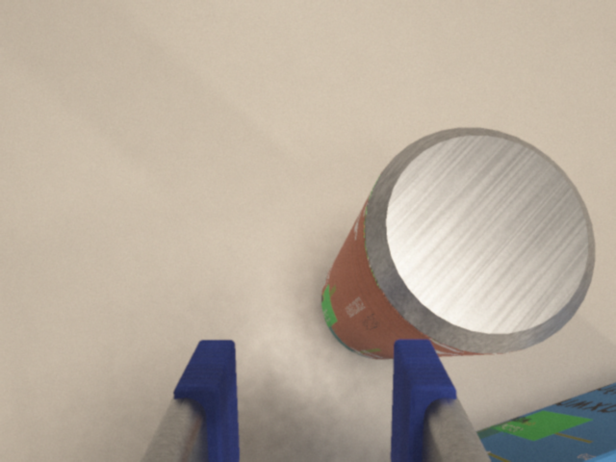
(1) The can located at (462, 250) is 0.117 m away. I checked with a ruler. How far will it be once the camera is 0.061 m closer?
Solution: 0.056 m
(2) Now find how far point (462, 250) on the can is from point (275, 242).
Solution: 0.153 m
